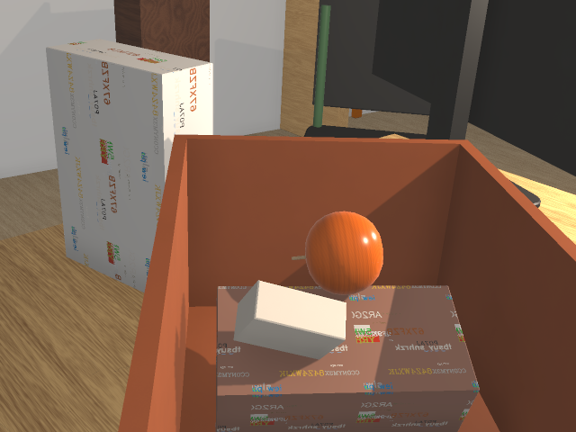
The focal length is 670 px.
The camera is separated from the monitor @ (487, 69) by 85 cm.
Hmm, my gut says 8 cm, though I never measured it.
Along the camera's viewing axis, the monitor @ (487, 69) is 85 cm out.
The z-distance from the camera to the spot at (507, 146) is 348 cm.
